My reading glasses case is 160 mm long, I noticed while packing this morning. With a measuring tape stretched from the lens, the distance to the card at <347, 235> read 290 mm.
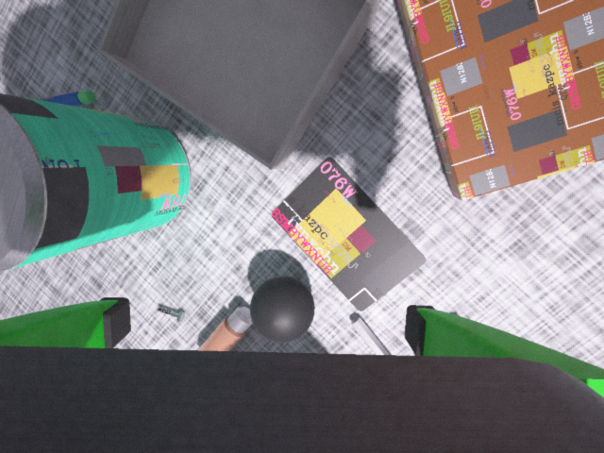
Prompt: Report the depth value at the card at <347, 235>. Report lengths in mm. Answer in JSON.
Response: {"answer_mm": 290}

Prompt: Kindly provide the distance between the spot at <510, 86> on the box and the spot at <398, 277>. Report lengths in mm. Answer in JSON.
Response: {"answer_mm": 156}

